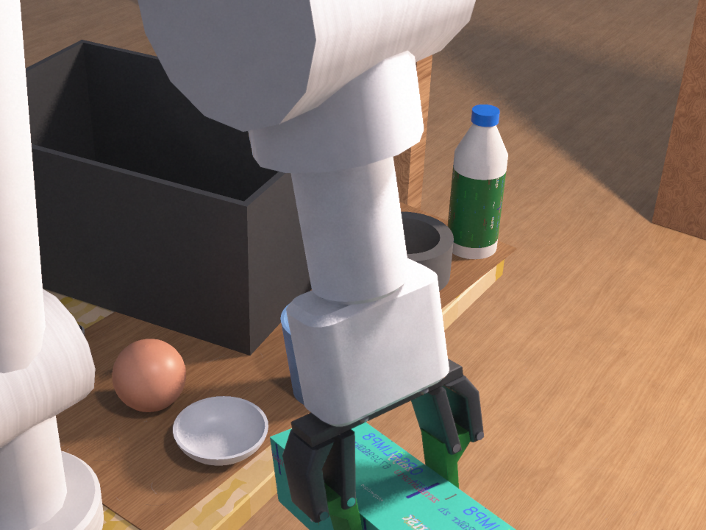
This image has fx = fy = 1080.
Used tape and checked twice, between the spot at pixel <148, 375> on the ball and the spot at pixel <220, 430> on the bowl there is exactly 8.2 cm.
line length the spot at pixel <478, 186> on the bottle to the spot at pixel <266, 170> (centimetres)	25.8
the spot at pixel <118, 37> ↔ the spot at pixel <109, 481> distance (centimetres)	346.2
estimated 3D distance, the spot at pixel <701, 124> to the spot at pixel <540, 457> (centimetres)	112.6
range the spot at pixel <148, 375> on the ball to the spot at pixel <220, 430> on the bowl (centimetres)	8.2
